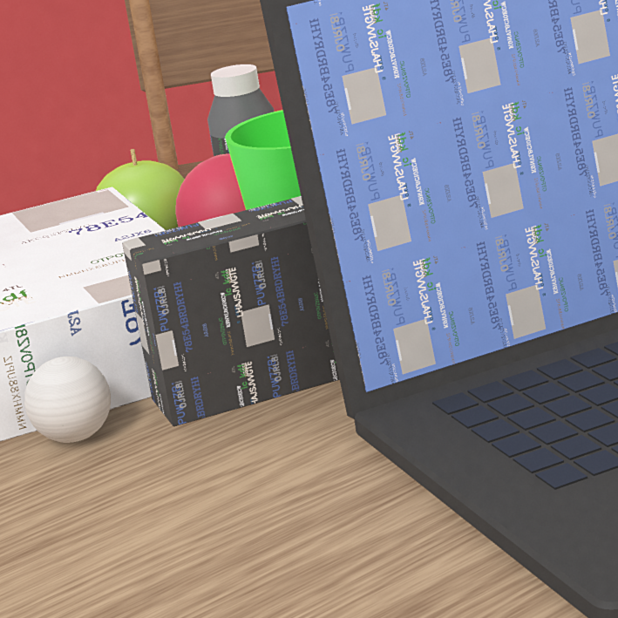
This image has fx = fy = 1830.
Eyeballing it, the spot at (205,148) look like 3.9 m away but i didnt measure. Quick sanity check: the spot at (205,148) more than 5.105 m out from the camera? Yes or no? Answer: no
